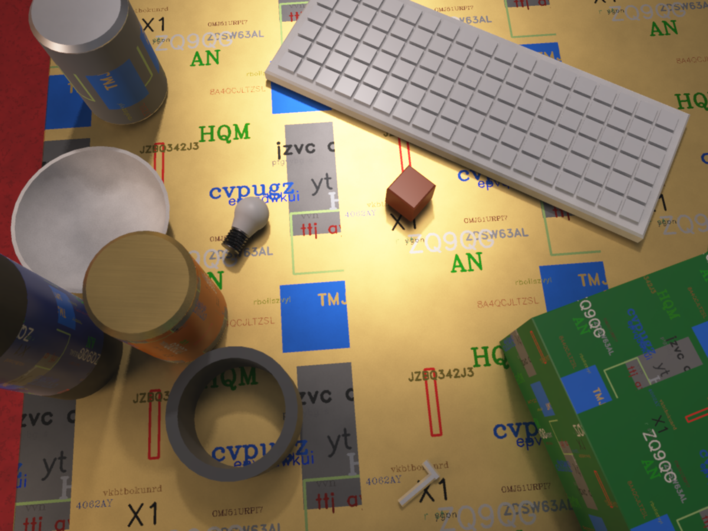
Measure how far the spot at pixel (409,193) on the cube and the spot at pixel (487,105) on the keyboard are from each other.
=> 4.5 inches.
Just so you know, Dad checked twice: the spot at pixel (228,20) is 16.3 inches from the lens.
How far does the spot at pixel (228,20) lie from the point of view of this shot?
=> 16.3 inches.
